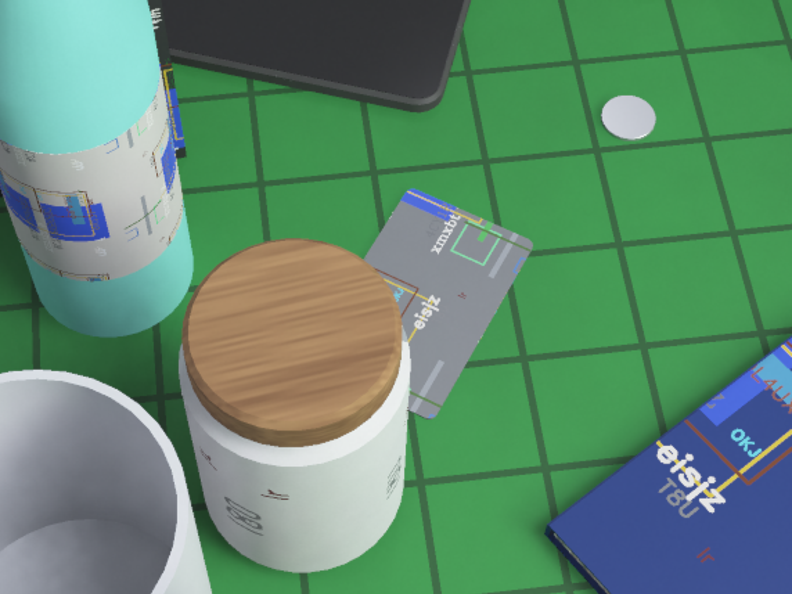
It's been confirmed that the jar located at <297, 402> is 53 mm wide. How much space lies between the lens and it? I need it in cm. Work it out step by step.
Physical size = 5.3 cm (your figure)
Endpoints: (184, 405), (407, 405)
Apparent size = 407 - 184 = 223 px
Focal length ~ 1580 px
Depth = focal length * physical size / apparent size = 1580 * 5.3 / 223 = 37.6 cm
